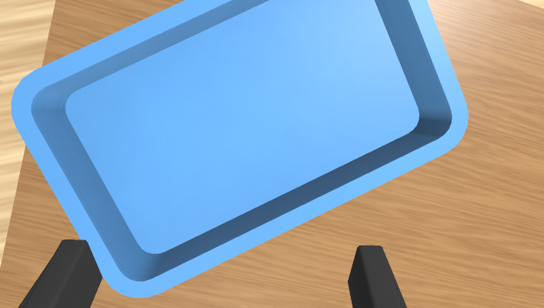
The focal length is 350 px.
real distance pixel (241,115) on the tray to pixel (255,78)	0.8 inches.
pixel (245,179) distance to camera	7.6 inches.
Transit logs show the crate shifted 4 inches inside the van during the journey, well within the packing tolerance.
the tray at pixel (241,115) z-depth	7.4 inches.
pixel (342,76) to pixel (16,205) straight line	7.3 inches.
